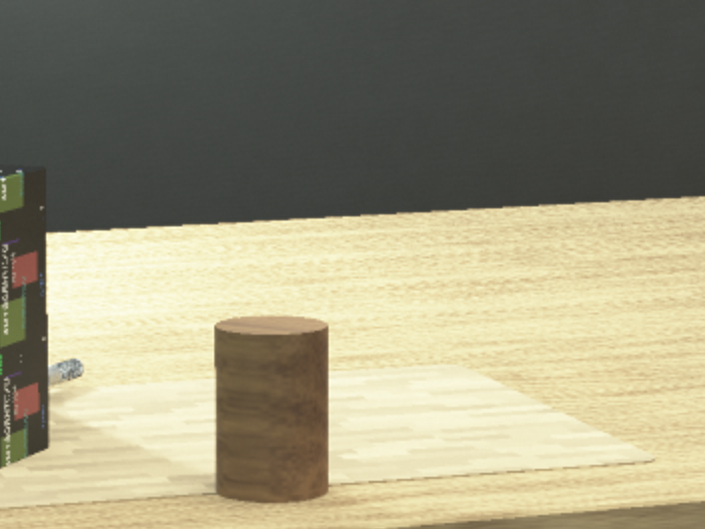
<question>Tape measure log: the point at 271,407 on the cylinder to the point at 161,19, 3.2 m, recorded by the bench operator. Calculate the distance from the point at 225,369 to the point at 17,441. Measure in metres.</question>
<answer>around 0.2 m</answer>
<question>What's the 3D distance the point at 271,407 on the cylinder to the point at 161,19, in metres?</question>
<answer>3.2 m</answer>
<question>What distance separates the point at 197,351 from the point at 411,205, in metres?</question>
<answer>around 2.66 m</answer>
